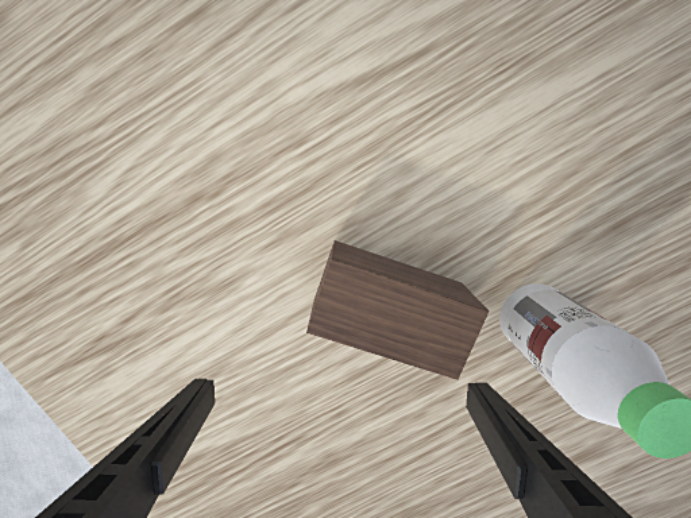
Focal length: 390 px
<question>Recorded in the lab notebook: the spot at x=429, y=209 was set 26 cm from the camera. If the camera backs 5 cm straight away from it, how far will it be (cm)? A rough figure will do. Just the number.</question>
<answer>31</answer>
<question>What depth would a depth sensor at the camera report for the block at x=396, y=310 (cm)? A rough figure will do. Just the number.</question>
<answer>22</answer>
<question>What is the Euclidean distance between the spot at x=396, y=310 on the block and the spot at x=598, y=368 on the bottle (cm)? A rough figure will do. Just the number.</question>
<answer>10</answer>
